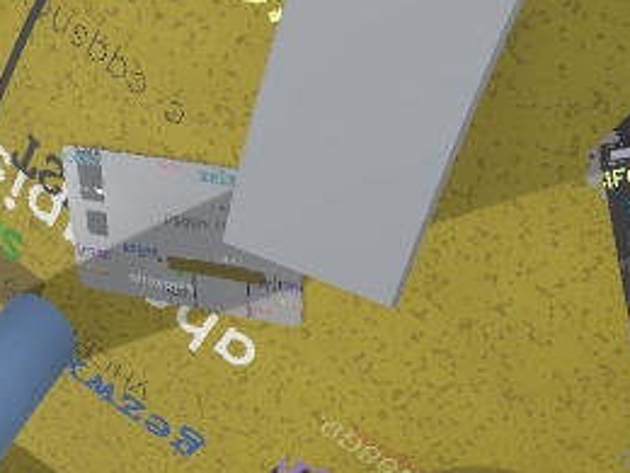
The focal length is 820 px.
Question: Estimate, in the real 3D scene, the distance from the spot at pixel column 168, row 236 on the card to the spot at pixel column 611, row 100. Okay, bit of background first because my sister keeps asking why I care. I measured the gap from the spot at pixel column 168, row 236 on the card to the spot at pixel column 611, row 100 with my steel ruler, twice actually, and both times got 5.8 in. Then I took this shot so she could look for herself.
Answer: 5.8 in

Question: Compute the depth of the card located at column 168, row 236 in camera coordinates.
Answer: 10.7 in

